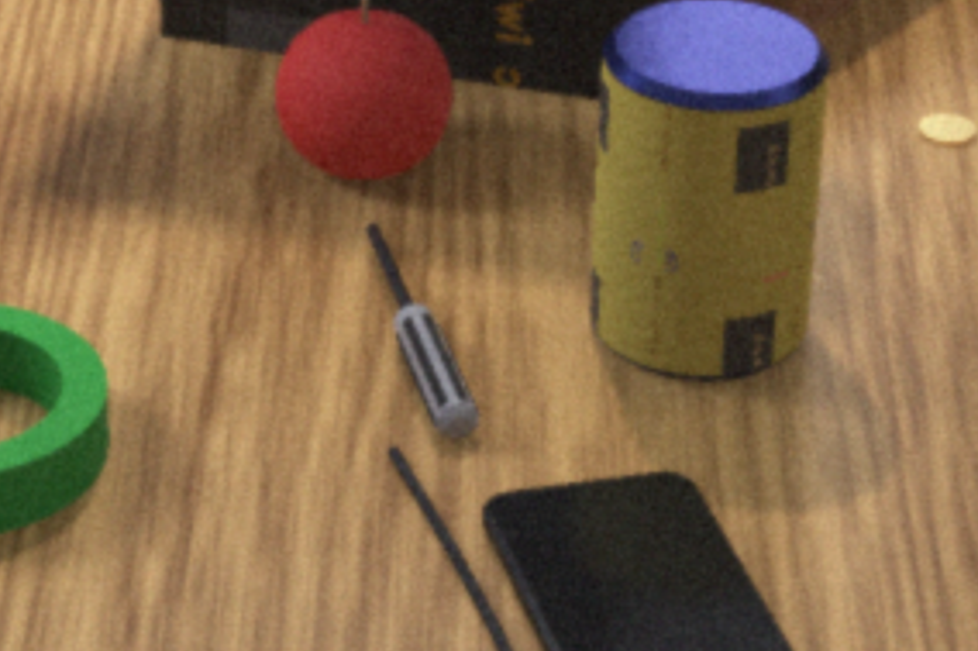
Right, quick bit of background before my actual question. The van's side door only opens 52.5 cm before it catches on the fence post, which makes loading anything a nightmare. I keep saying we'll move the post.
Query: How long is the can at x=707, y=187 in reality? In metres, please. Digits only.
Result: 0.13
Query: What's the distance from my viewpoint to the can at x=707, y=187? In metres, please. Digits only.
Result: 1.23
